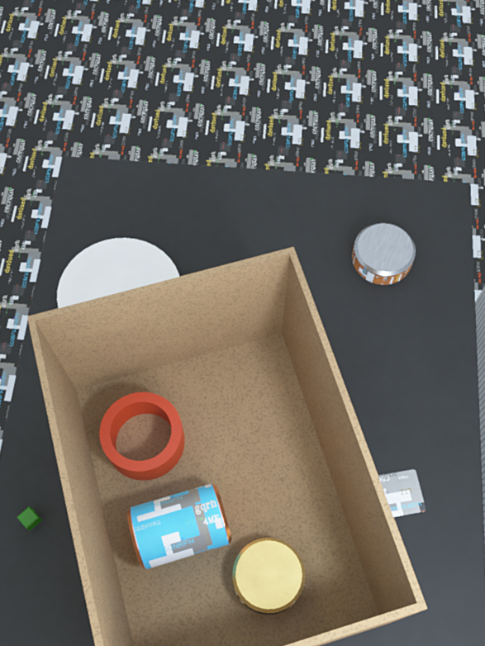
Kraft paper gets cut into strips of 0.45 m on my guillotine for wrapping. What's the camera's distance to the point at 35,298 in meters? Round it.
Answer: 1.09 m
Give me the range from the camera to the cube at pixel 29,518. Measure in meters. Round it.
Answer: 0.94 m
